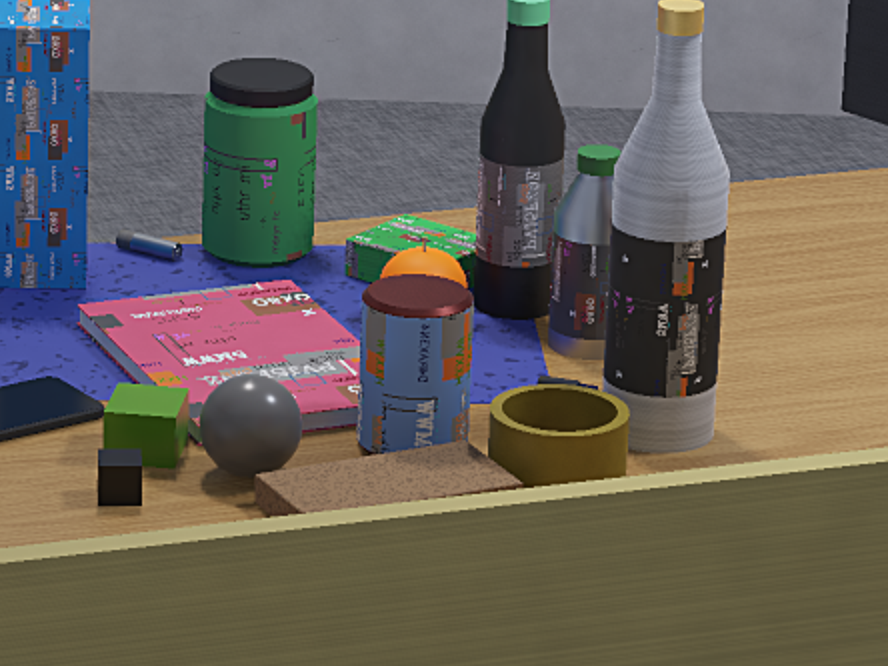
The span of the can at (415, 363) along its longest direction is 0.4 ft.
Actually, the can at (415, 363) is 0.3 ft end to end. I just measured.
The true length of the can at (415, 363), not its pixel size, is 0.3 ft.
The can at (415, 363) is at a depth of 8.8 ft.
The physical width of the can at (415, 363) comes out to 0.2 ft.
